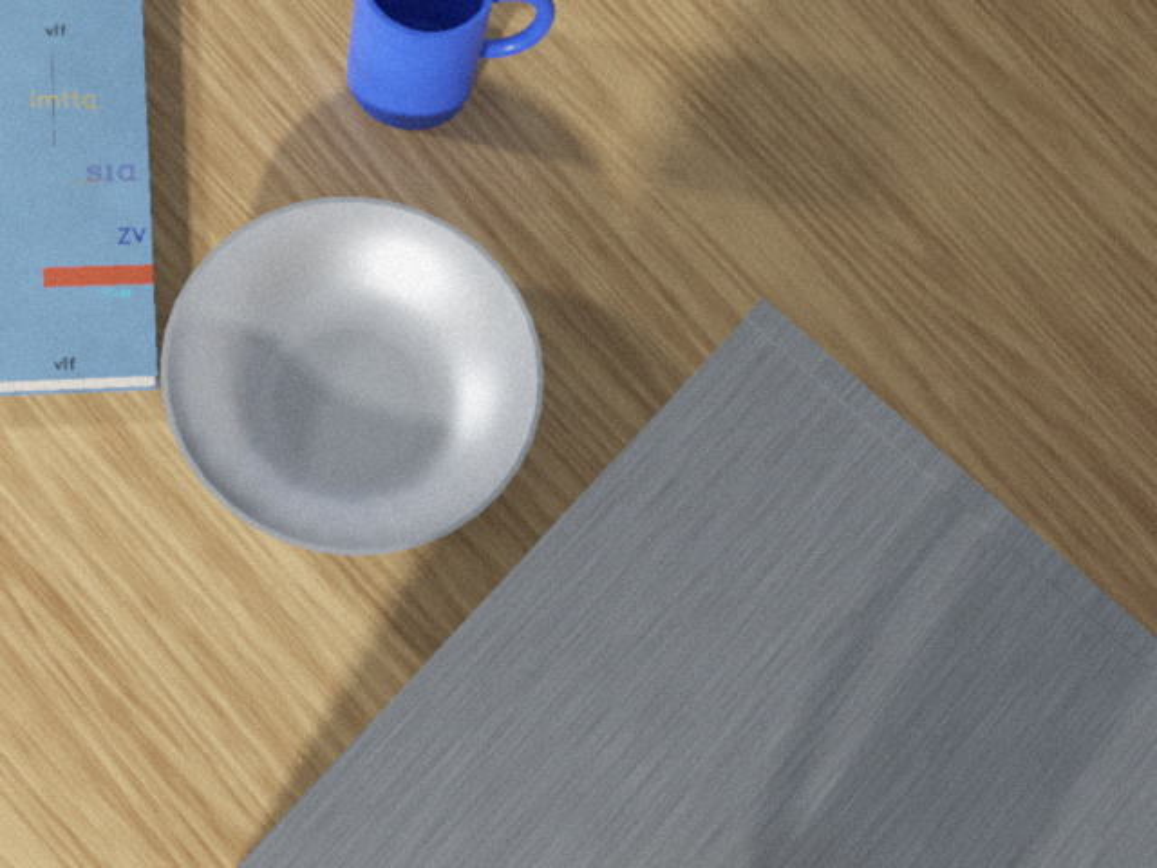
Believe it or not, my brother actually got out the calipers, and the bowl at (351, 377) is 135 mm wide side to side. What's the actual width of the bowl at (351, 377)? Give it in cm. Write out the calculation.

Actual size = 13.5 cm (given)
Answer: 13.5 cm
